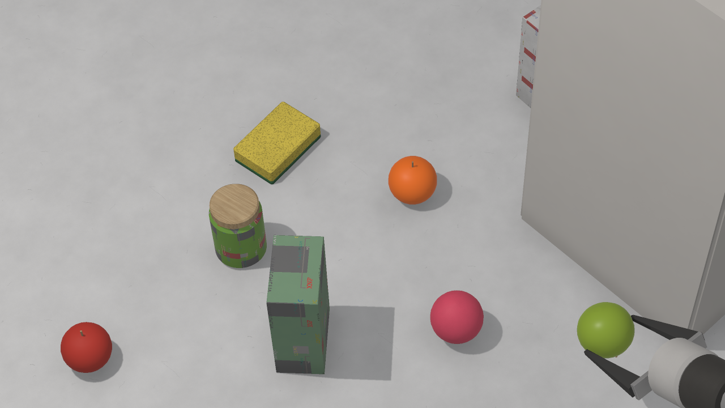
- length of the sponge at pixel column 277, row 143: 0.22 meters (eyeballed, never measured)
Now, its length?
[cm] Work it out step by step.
Distance from the camera ≈ 215.3 cm
Opposite edges: (249, 170), (304, 114)
Apparent span = sqrt((304 - 249)^2 + (170 - 114)^2) = 78 px
Focal length ≈ 1580 px
Physical span = distance from the camera * apparent span / focal length = 215.3 * 78 / 1580 = 10.6 cm
